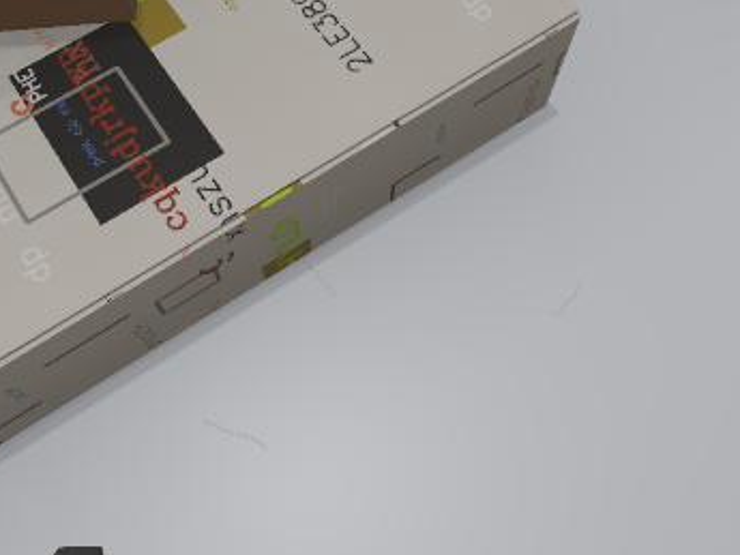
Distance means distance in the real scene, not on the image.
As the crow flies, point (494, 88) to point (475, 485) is 2.9 in.
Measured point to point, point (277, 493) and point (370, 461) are 0.7 in apart.
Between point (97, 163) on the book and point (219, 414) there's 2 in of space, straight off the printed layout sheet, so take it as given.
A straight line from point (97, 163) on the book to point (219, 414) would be 2 in long.
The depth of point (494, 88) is 5.7 in.
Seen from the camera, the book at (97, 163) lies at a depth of 5.1 in.
